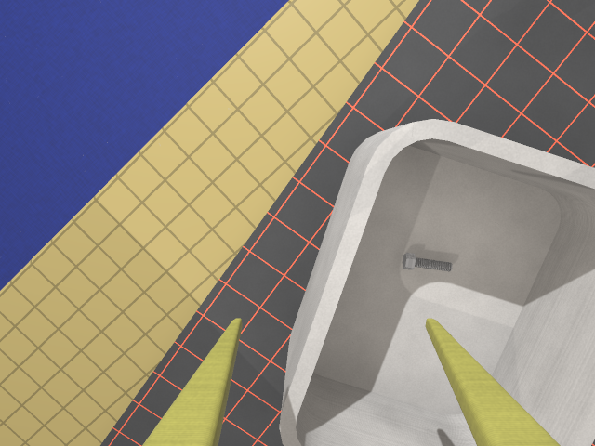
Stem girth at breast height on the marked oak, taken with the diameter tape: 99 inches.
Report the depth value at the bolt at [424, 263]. Close to 7.9 inches.
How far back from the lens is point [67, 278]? Close to 8.7 inches.
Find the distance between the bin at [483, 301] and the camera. Maybe 8.2 inches.
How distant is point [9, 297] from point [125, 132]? Estimated: 34.7 inches.
